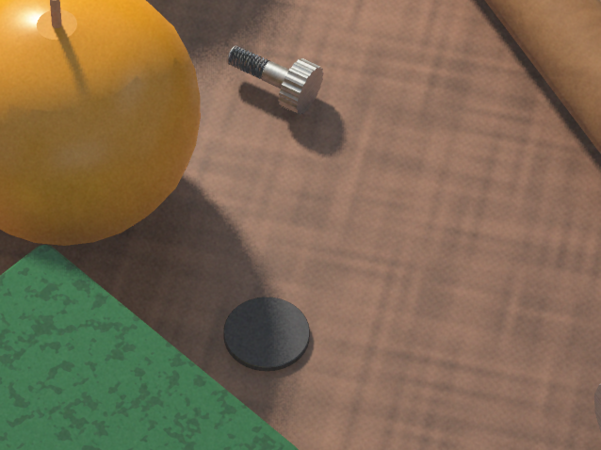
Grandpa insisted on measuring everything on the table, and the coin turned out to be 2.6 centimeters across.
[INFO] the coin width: 2.6 centimeters
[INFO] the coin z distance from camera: 79.6 centimeters
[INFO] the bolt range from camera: 84.5 centimeters
